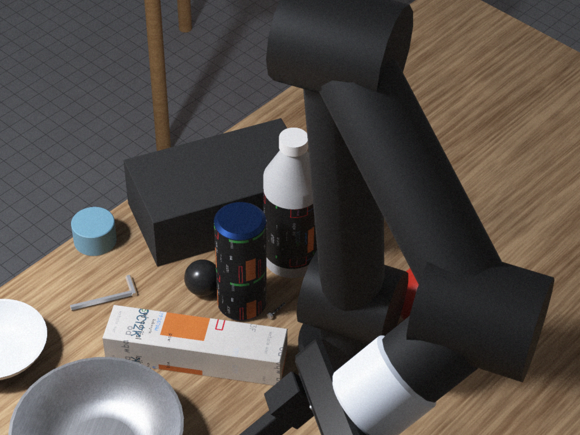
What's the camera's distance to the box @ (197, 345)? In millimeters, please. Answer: 1369 mm
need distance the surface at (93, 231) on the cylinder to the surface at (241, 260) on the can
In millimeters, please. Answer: 207 mm
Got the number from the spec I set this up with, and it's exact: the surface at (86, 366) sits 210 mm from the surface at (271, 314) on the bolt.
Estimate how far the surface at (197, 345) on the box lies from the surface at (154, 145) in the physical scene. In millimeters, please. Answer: 1298 mm
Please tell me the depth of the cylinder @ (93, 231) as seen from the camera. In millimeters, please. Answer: 1503 mm
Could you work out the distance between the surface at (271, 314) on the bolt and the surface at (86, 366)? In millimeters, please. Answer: 210 mm
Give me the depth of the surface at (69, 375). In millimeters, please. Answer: 1364 mm
